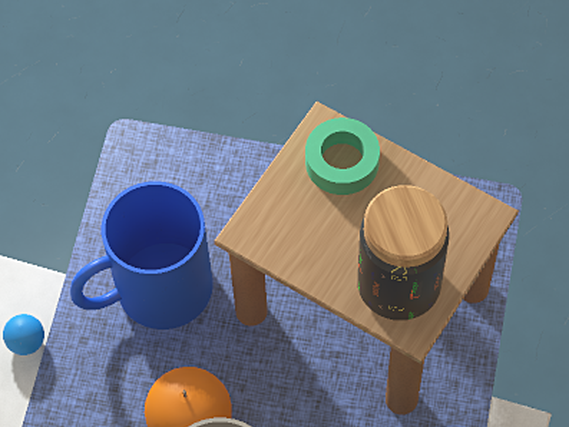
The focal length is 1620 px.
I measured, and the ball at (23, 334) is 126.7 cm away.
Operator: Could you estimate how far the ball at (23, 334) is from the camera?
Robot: 126.7 cm.
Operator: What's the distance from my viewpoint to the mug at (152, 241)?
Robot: Around 132.4 cm.
